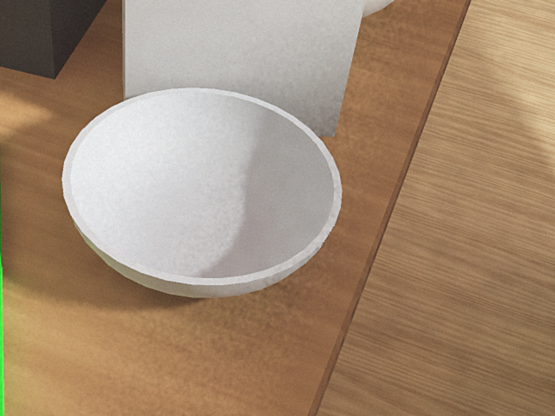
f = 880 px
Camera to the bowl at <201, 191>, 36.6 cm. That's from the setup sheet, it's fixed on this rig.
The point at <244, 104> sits 37 cm from the camera.
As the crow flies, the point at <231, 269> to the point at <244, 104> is 7.4 cm.
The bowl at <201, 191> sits 36.6 cm from the camera.
